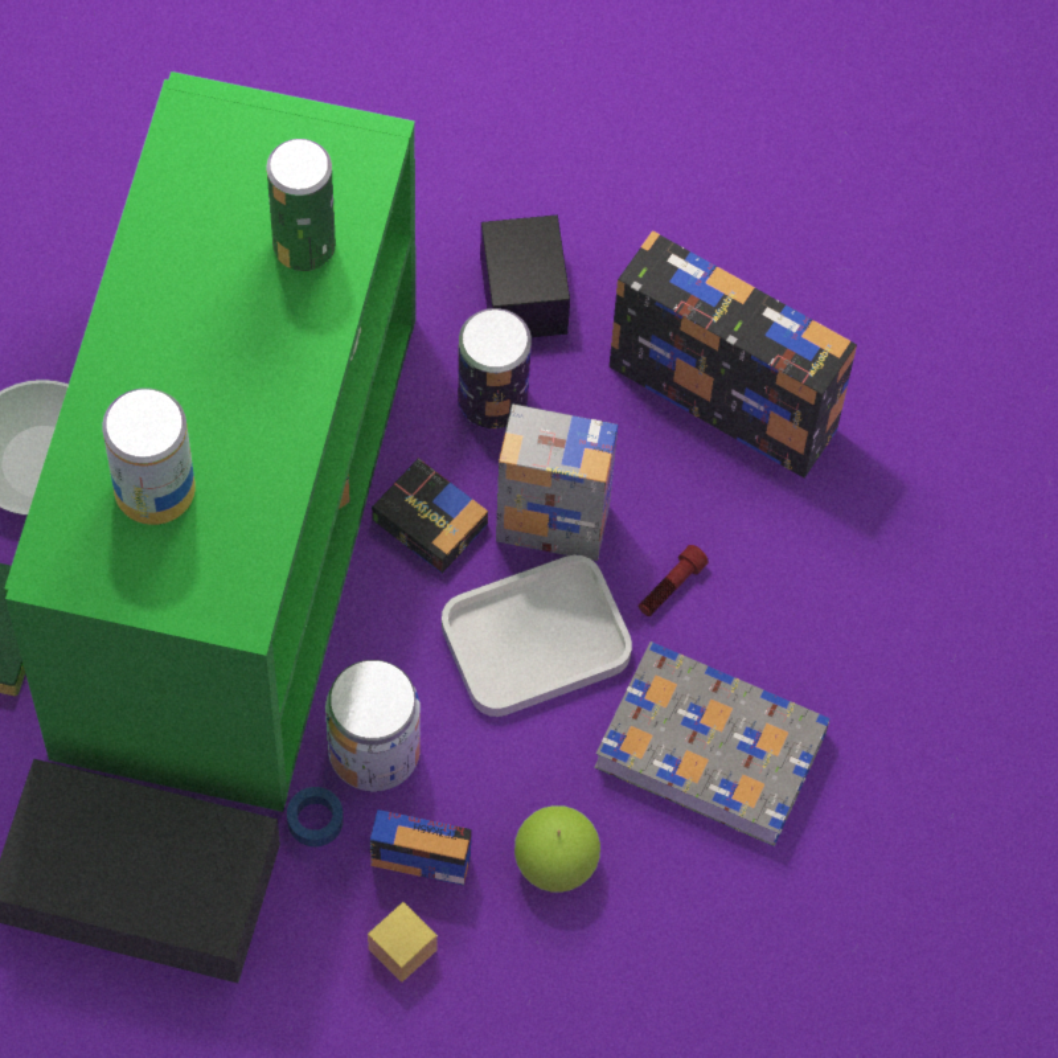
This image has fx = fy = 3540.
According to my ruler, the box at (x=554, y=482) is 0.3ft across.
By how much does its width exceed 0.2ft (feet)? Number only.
0.1
